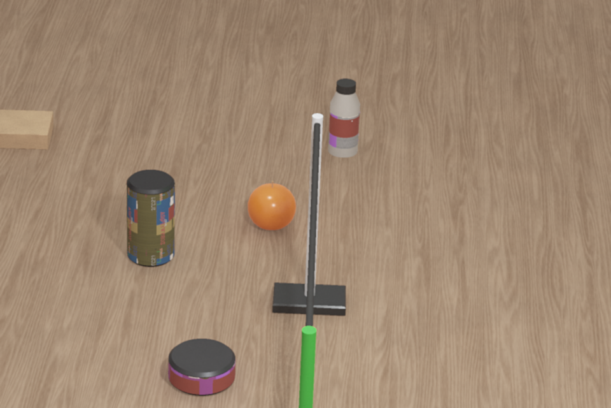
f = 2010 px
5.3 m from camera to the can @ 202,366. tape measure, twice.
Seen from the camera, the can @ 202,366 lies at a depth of 5.3 m.
